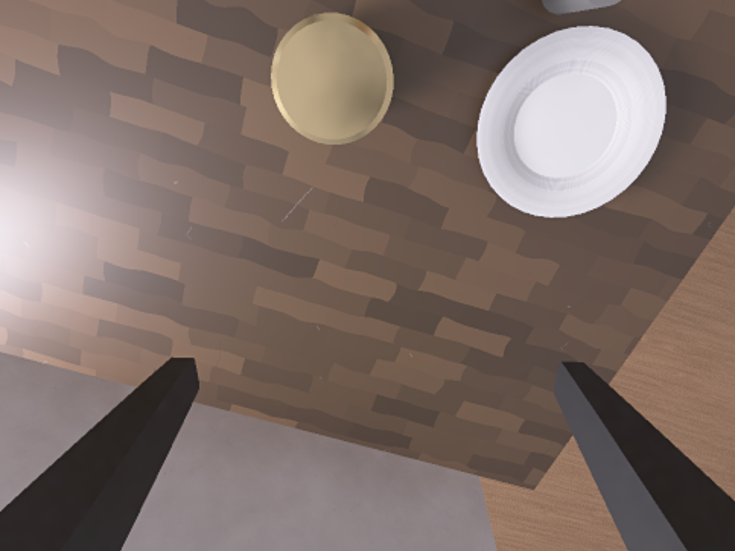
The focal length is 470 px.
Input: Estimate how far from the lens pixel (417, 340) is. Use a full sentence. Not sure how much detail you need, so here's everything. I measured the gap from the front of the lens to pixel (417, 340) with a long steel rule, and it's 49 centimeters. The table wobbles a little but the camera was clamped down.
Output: Pixel (417, 340) has a depth from the camera of 49 centimeters.
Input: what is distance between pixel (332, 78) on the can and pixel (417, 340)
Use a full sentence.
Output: Going straight from pixel (332, 78) on the can to pixel (417, 340) covers 29.1 centimeters.
